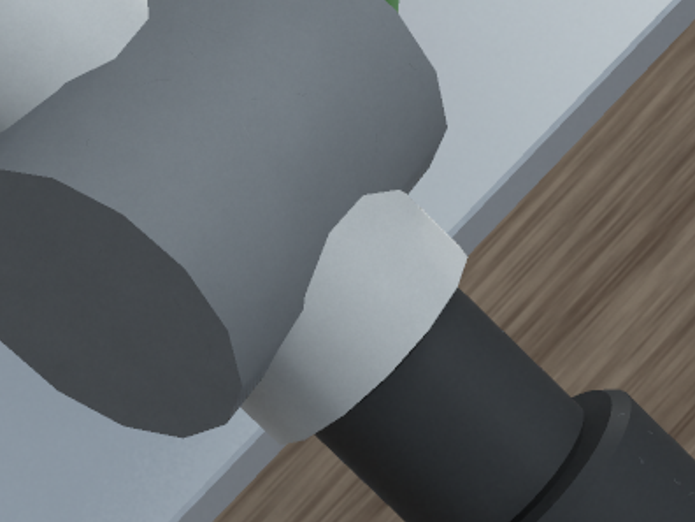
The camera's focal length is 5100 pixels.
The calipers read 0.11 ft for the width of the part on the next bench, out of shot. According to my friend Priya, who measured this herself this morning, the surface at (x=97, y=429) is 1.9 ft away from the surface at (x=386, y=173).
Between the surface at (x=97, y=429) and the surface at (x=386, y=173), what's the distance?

1.9 ft

